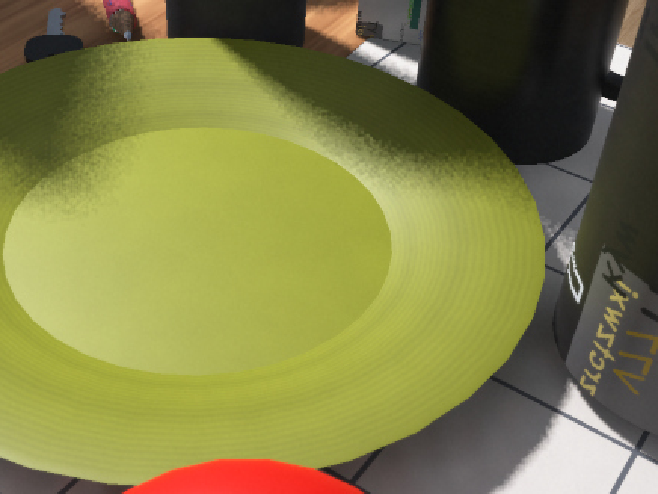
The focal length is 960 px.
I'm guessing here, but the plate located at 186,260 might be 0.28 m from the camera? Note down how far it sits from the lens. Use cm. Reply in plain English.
It's 29.5 centimeters away.
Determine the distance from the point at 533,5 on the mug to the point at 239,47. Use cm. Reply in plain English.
About 12 centimeters apart.
